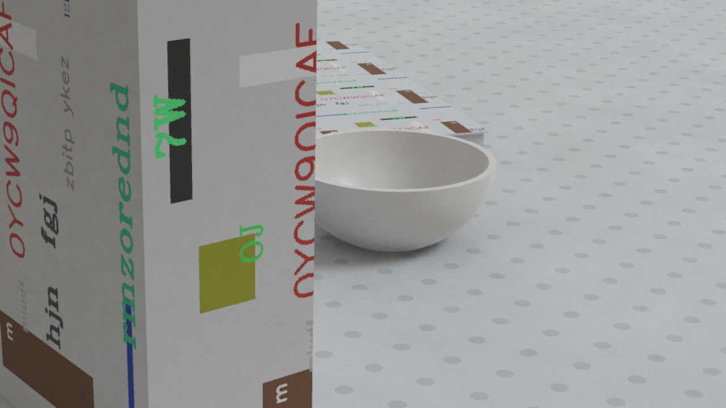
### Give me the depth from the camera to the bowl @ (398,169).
approximately 64.3 centimeters

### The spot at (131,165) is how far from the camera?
approximately 37.1 centimeters

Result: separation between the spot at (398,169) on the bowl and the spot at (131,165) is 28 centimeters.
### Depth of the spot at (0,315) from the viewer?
approximately 45.3 centimeters

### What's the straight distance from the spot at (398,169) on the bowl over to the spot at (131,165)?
28 centimeters

